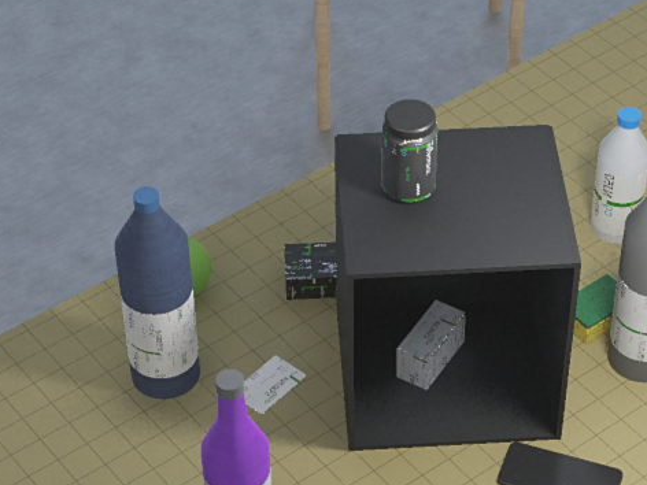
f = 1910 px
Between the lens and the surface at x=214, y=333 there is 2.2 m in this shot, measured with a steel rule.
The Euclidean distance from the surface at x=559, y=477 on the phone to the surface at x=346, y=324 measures 0.29 m.
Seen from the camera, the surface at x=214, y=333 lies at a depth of 2.2 m.
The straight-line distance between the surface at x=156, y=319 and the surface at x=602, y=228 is 0.58 m.
